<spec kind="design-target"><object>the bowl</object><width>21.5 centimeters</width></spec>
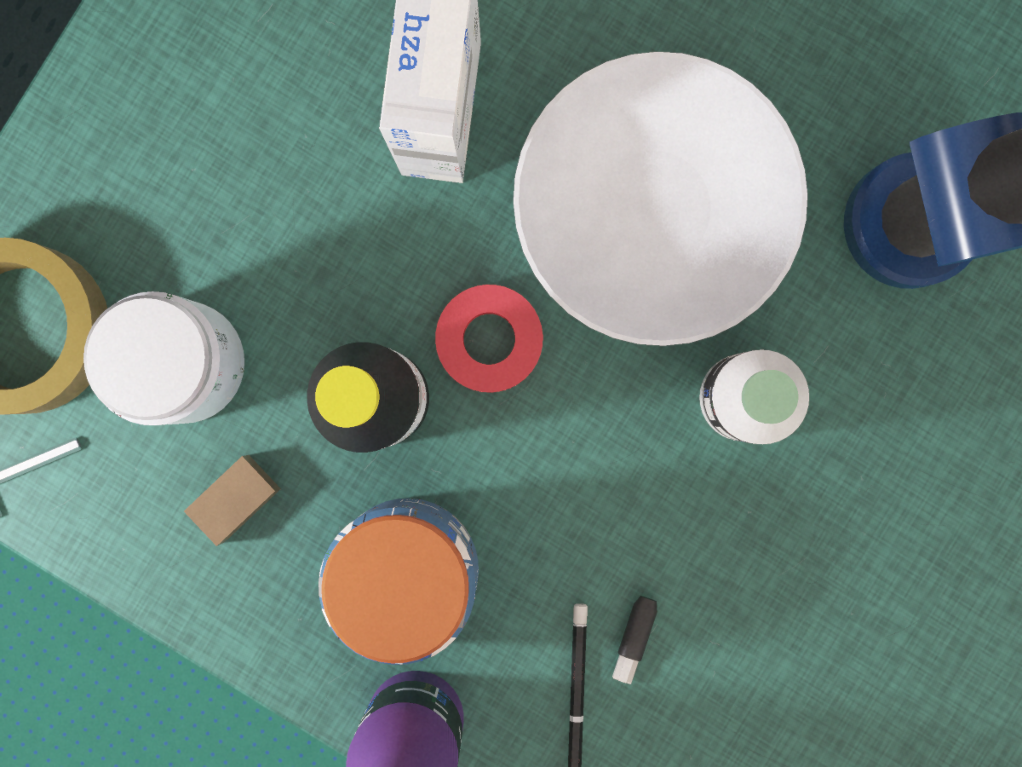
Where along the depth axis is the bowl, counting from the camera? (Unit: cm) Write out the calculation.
Actual size ≈ 17.2 cm
Edges: (530, 263), (790, 133)
Apparent size = sqrt((790 - 530)^2 + (263 - 133)^2) = 291 px
Focal length ≈ 1750 px
Depth = focal length * actual size / apparent size = 1750 * 17.2 / 291 = 103.4 cm
